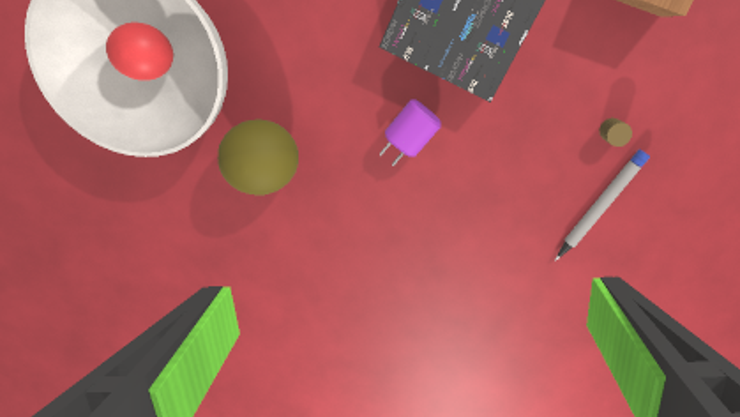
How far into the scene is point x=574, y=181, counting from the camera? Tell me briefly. About 33.3 centimeters.
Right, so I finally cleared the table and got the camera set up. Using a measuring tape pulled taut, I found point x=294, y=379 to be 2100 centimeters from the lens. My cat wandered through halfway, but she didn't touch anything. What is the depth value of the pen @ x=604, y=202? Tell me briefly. Around 32.6 centimeters.
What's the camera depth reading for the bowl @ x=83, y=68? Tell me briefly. Around 33.8 centimeters.
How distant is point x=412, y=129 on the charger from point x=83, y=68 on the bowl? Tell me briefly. Roughly 24.5 centimeters in a straight line.
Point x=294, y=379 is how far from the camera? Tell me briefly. Roughly 46.3 centimeters. The 2100 centimeters figure must have the wrong number or unit.
